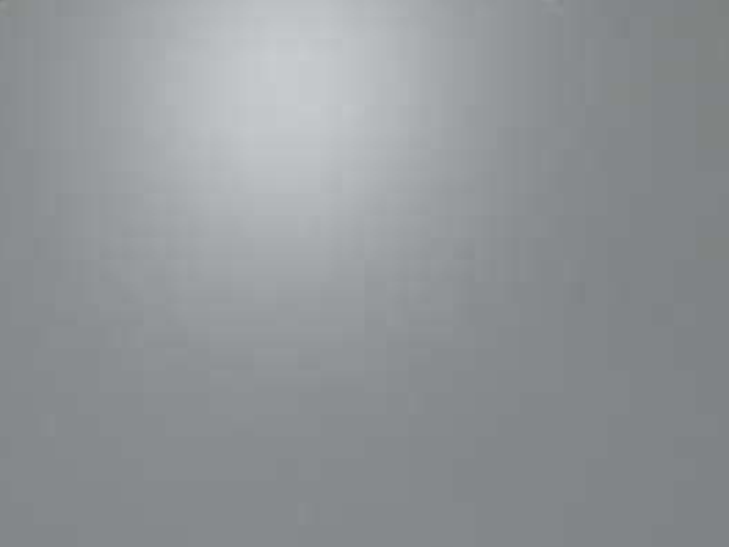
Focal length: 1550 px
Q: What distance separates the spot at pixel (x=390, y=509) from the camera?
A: It's 28.5 centimeters away.
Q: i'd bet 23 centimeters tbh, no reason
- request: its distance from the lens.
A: It's about 28.5 centimeters away.
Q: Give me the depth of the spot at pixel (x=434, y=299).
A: I'd say 25.5 centimeters.
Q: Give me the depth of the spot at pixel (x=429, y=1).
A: I'd say 22.2 centimeters.
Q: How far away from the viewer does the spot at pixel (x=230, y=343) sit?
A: Looks like 26.4 centimeters.
